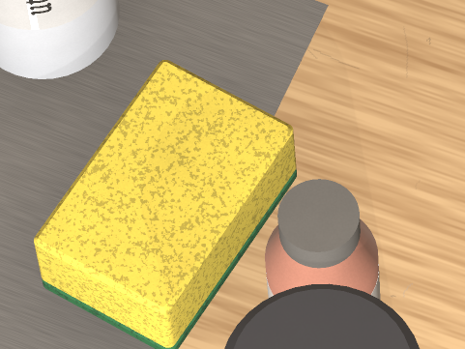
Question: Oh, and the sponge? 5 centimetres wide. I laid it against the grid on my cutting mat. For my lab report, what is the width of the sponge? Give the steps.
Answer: Real size = 5.0 cm (given)
No estimate is needed, so the answer is 5.0 cm.
